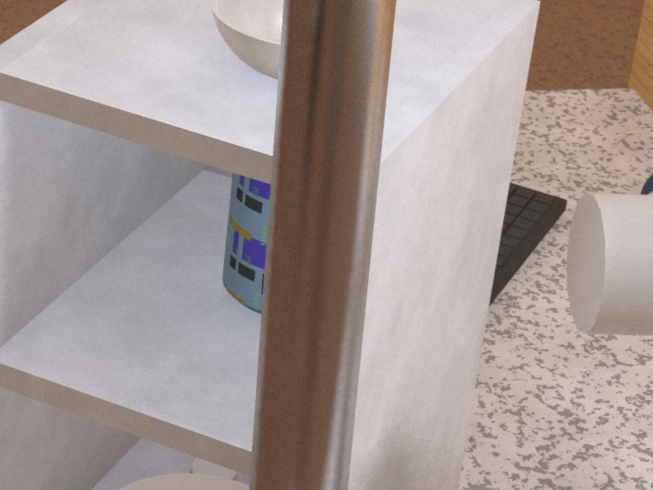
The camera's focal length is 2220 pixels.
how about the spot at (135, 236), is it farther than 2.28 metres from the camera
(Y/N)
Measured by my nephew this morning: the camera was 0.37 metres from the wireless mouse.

N

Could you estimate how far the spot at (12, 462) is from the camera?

around 1.45 metres

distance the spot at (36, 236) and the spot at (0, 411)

around 0.12 metres

